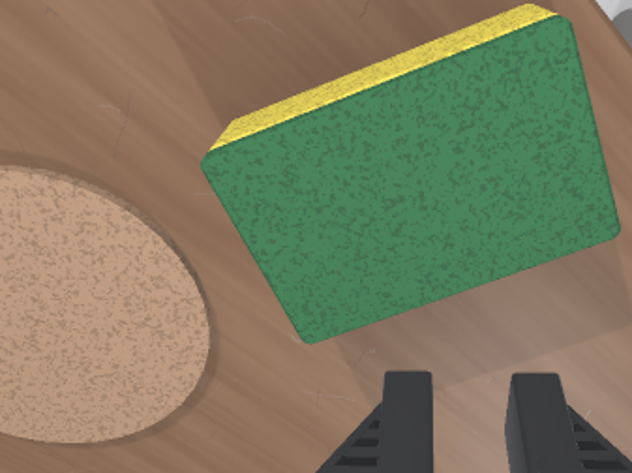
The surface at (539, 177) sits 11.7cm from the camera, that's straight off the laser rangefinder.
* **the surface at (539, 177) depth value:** 11.7cm
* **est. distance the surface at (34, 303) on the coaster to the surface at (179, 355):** 4cm
